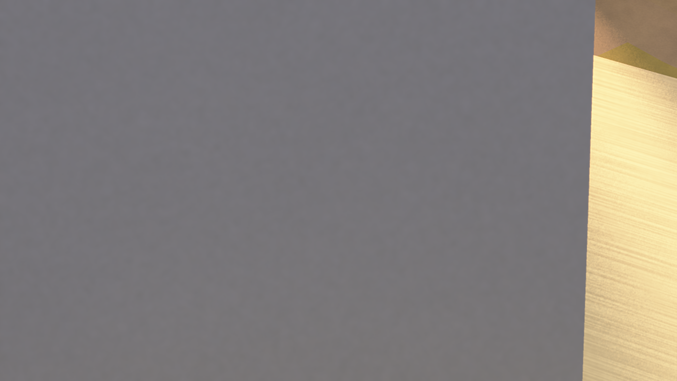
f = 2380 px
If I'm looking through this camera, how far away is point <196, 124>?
~0.656 meters
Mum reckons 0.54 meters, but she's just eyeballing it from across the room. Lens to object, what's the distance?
~0.656 meters
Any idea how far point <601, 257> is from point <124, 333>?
~0.197 meters
